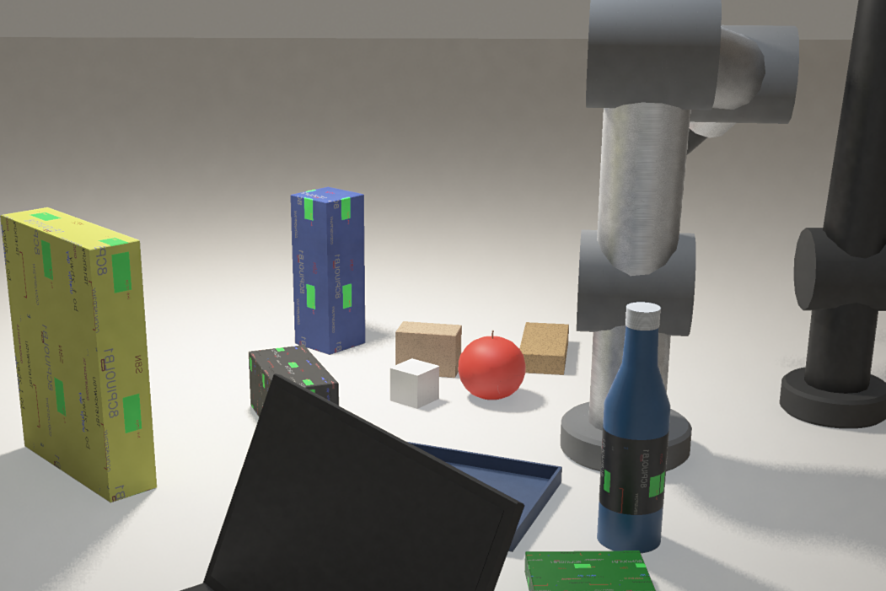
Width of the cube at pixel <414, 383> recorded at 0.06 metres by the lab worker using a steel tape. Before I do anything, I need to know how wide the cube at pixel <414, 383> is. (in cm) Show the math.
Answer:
Actual size: about 6.0 cm (your figure)
No estimate is needed, so the answer is 6.0 cm.
